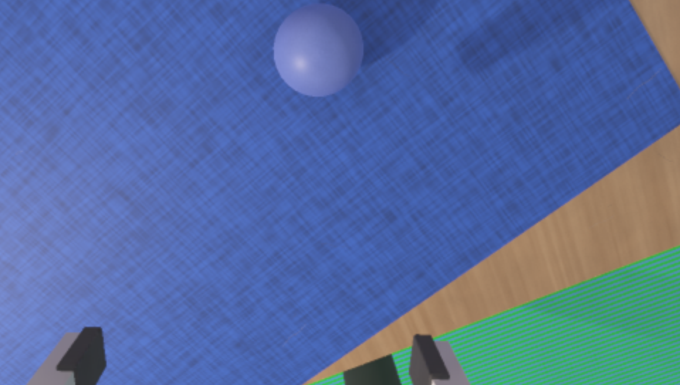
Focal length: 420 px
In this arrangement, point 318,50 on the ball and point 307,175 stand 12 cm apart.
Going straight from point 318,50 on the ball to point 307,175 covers 12 cm.
